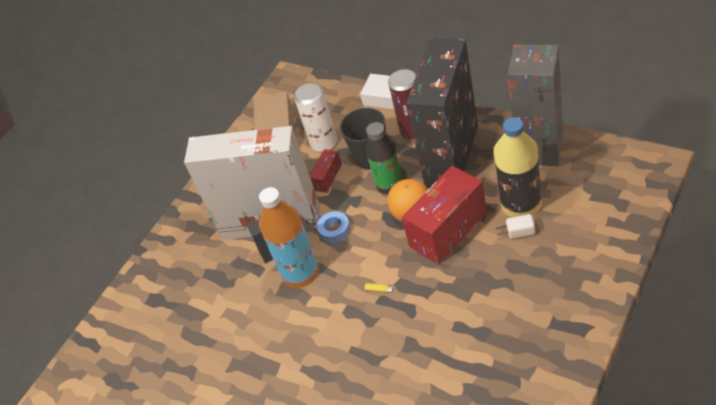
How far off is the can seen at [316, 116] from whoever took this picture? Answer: 1.73 m.
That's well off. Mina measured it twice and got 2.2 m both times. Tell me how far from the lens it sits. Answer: 2.2 m.
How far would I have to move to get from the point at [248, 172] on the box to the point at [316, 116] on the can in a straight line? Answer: 0.28 m.
